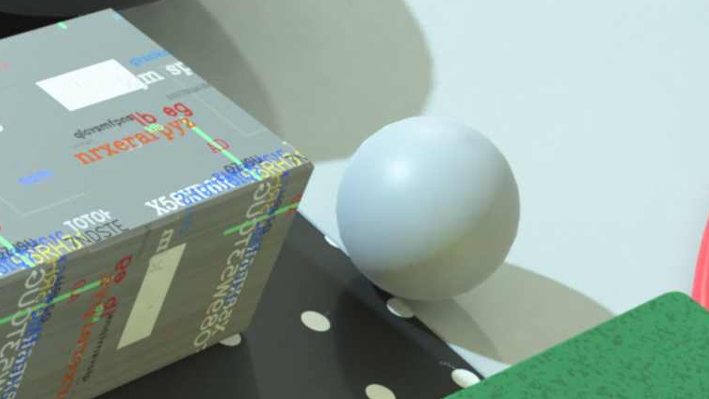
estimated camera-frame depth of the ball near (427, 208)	50 cm.
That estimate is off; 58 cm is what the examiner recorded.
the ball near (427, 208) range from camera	58 cm.
